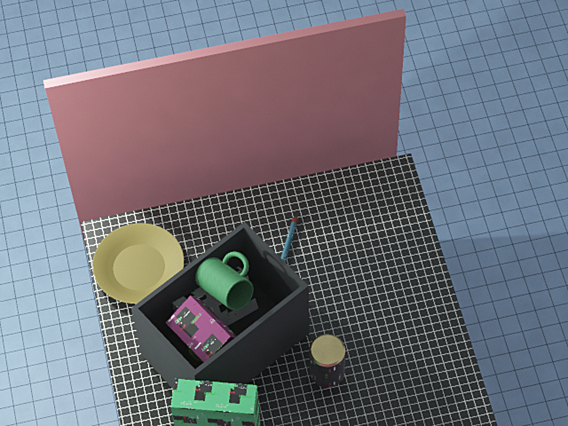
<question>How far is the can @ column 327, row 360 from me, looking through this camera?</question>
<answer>3.45 m</answer>
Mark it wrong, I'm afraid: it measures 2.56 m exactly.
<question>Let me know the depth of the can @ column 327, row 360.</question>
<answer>2.56 m</answer>
